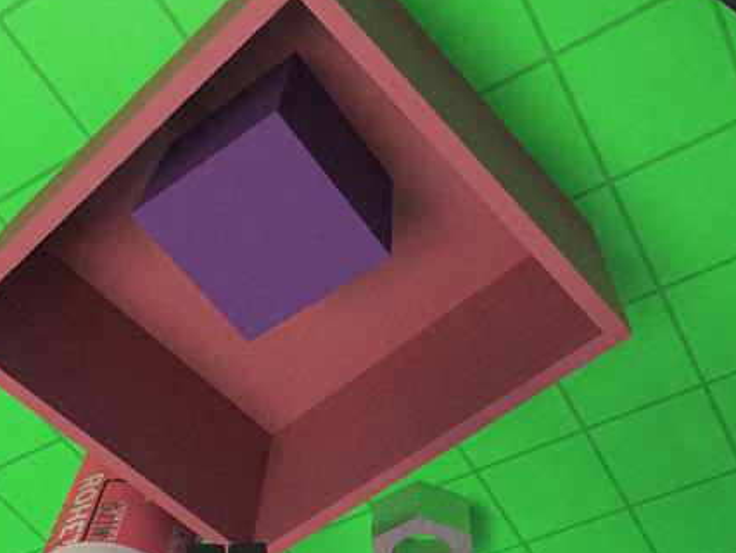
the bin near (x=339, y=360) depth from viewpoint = 32 cm
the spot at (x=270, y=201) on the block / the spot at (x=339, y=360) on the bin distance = 10.1 cm
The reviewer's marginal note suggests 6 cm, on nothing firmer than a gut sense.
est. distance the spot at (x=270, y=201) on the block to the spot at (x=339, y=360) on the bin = 10.1 cm
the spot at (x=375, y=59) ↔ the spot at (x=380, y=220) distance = 5.7 cm
